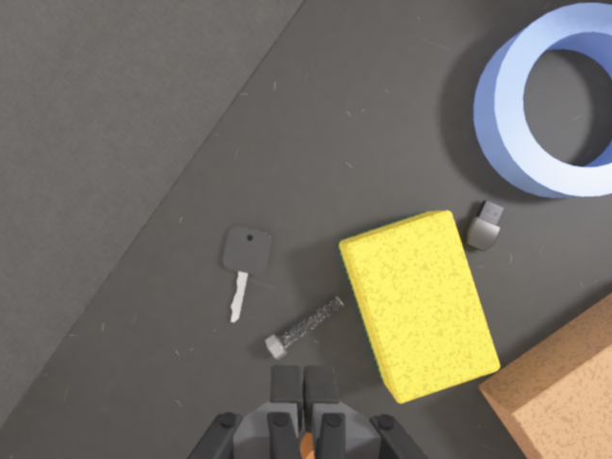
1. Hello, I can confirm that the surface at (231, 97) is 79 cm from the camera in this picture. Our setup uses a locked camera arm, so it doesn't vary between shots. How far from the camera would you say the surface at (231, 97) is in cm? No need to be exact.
79 cm
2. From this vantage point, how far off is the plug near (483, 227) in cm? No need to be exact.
~24 cm
